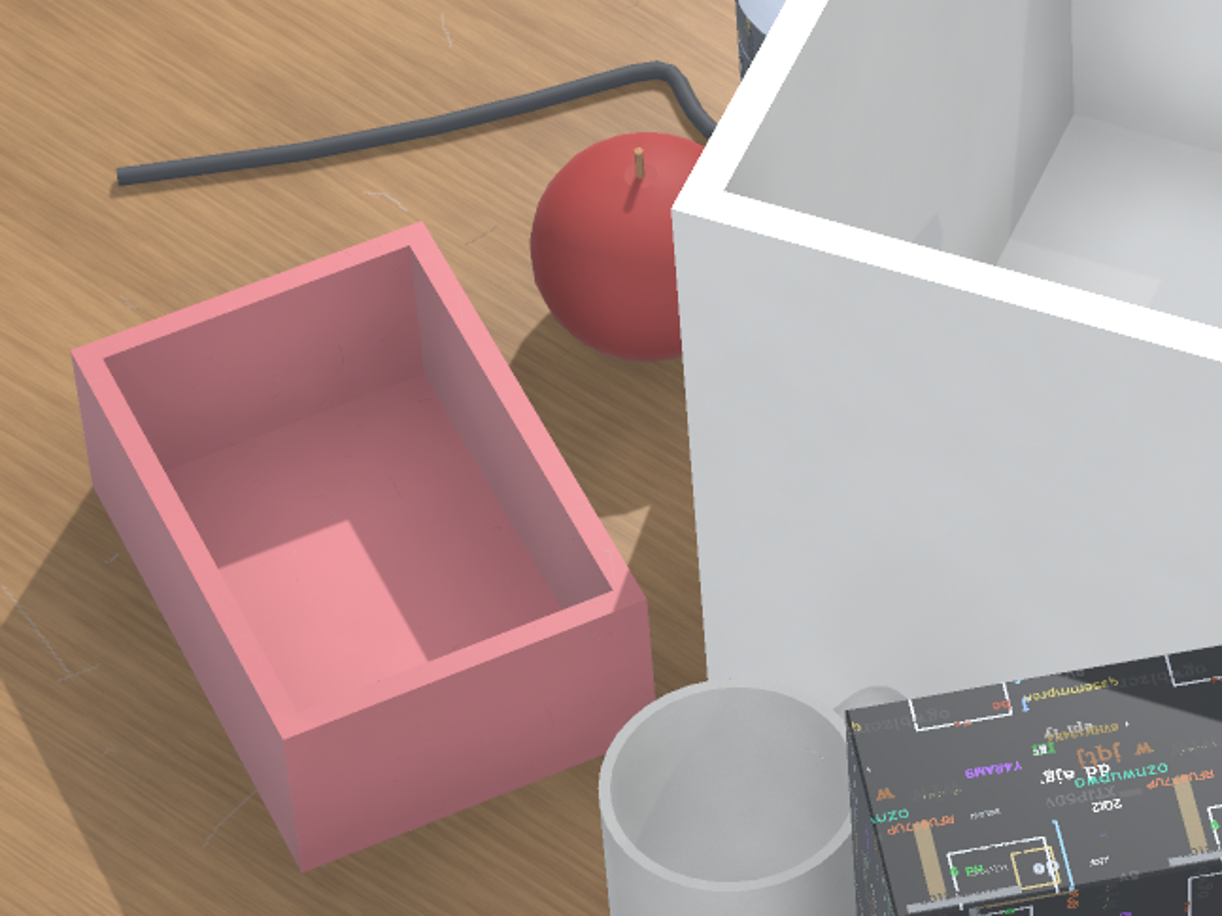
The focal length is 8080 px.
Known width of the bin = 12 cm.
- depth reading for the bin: 230 cm
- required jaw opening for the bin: 12 cm
